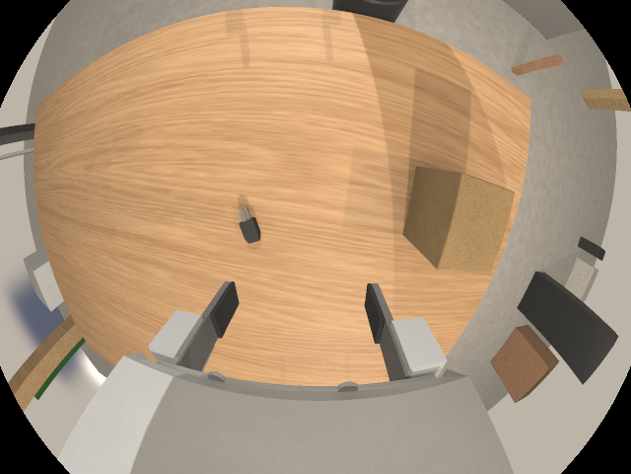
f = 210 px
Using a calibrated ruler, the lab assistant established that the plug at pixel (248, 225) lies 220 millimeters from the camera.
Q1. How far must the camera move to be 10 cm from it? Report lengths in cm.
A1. 12 cm

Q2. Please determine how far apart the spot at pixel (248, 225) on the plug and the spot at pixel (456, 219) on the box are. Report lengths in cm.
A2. approx. 19.8 cm

